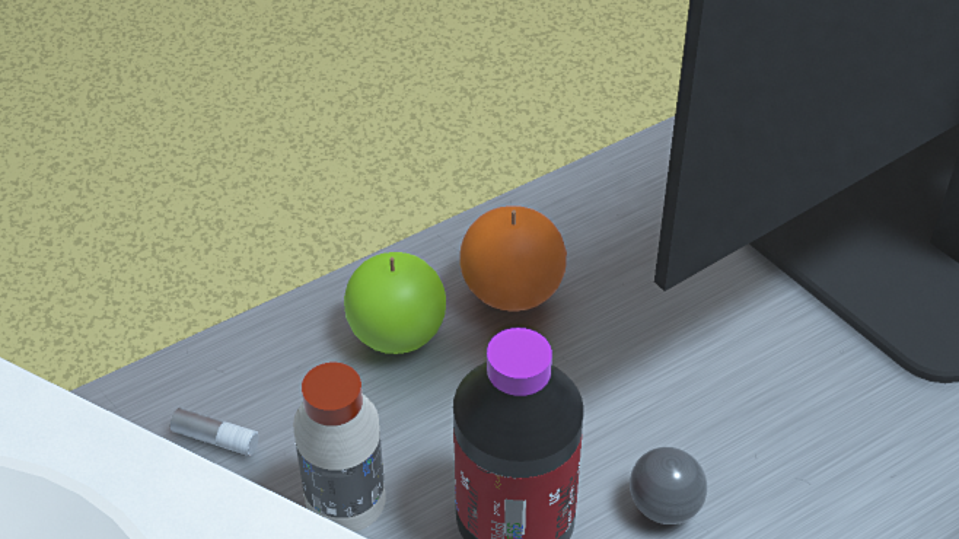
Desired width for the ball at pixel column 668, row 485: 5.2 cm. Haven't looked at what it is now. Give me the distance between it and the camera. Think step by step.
True span ≈ 3.8 cm
Edge pixels: (630, 485), (706, 485)
Span in the image = 706 - 630 = 76 px
Focal length ≈ 1340 px
Depth = focal length × true span / span in the image = 1340 × 3.8 / 76 = 67.0 cm
